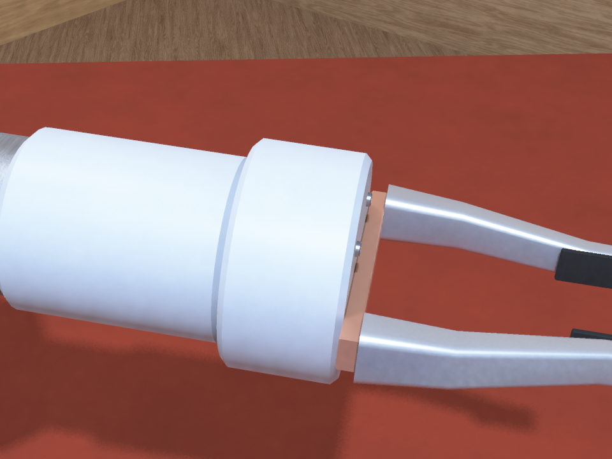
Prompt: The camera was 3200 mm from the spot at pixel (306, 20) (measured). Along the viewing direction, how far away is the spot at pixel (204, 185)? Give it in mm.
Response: 336 mm

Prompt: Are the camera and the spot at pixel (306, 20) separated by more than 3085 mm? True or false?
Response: true

